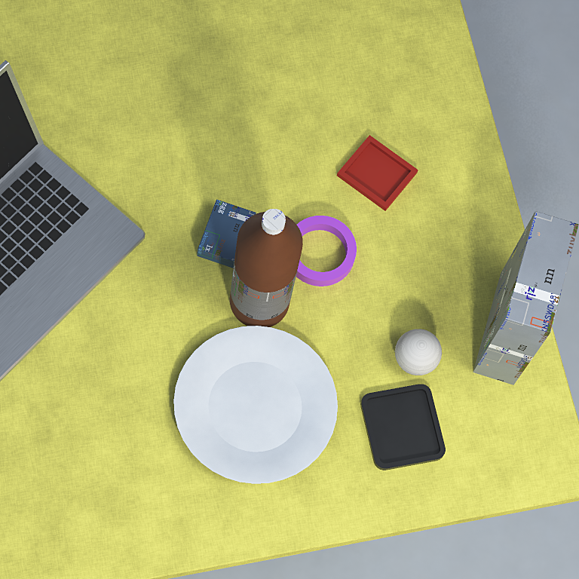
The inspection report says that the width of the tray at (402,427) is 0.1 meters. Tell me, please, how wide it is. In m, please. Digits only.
0.1

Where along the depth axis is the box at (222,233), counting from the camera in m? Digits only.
2.3

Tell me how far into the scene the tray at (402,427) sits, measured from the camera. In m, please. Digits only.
2.3

